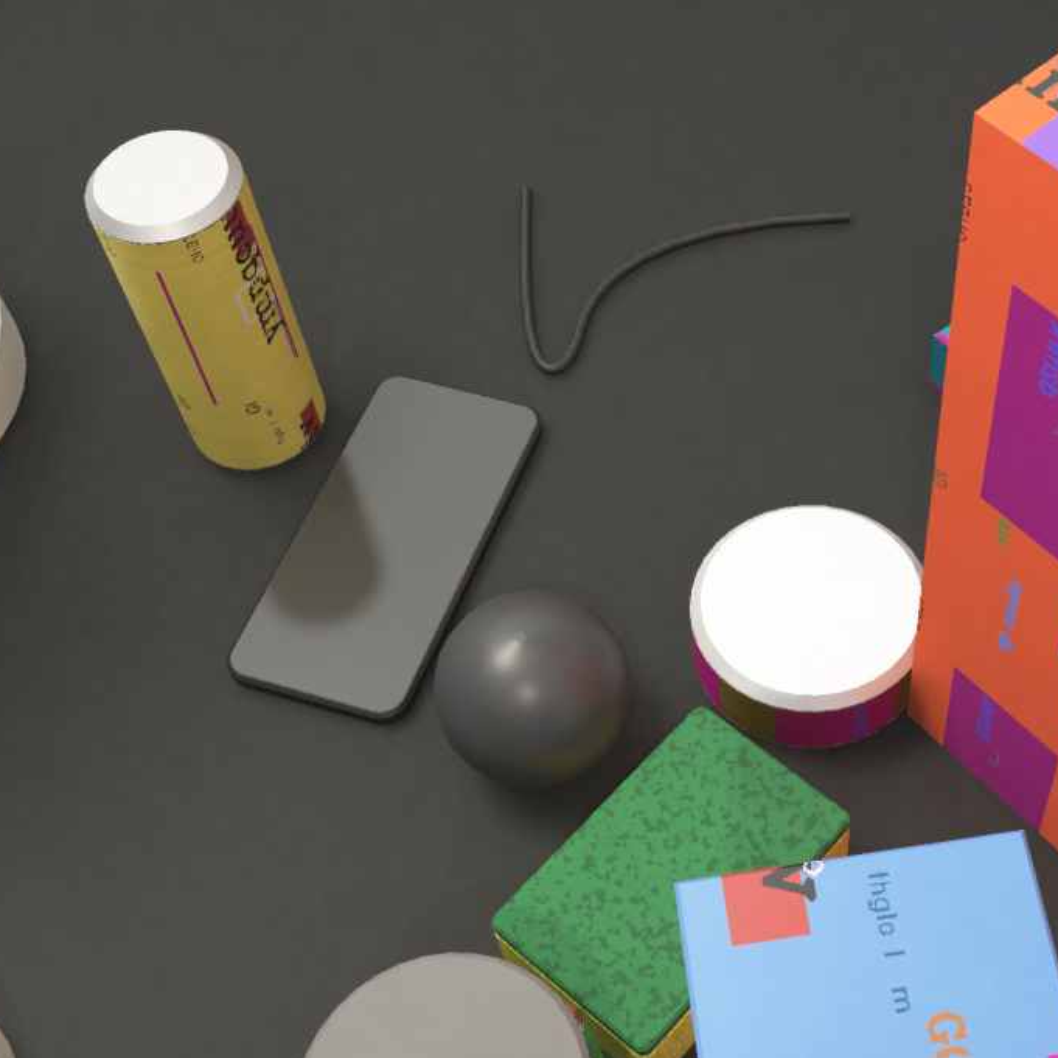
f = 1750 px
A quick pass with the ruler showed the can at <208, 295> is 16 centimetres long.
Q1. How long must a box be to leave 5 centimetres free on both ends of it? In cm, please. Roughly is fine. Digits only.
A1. 26

